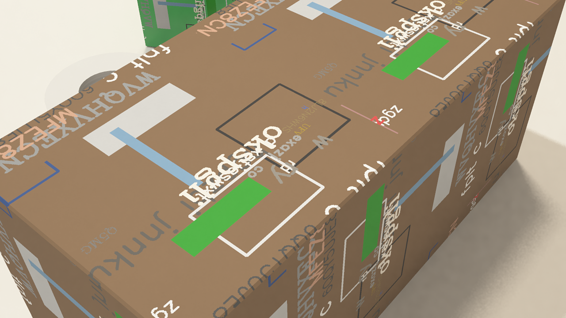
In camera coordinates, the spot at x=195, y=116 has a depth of 23 centimeters.
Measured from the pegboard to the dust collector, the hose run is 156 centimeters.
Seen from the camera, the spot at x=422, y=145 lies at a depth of 23 centimeters.
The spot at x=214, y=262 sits 18 centimeters from the camera.
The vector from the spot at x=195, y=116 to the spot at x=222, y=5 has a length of 19 centimeters.
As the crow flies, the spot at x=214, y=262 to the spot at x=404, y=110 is 9 centimeters.
